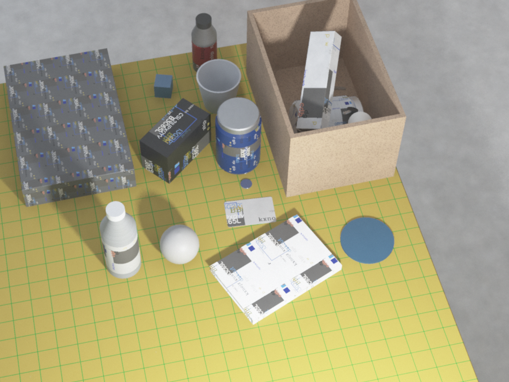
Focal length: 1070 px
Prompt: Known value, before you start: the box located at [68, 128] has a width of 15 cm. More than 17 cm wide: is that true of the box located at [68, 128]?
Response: no

